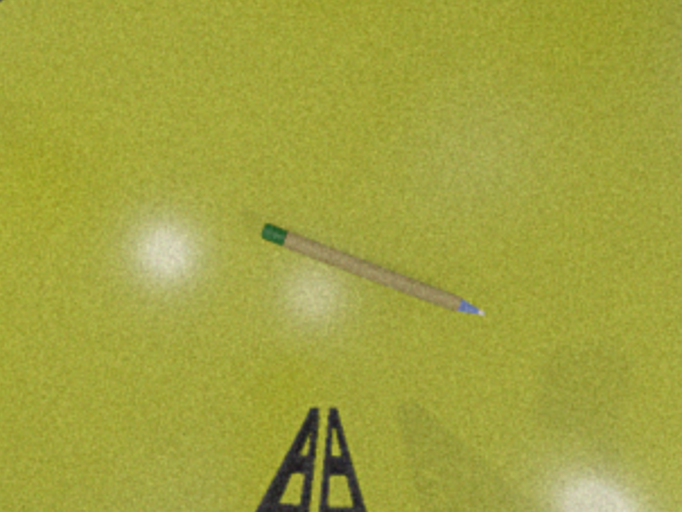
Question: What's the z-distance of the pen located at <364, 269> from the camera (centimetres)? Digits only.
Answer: 22.7

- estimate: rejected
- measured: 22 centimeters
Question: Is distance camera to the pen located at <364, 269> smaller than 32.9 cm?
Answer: Yes

